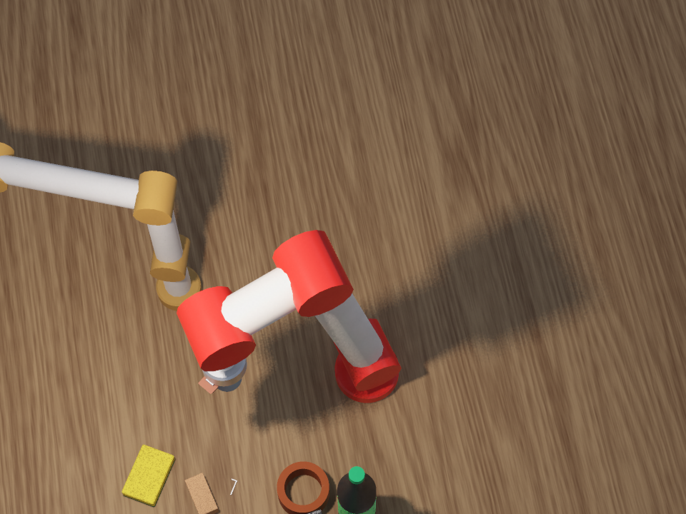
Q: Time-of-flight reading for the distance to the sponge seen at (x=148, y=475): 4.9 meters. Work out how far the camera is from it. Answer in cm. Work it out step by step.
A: Distance ≈ 490.0 cm (given)
There's nothing to calculate: the depth is 490.0 cm.
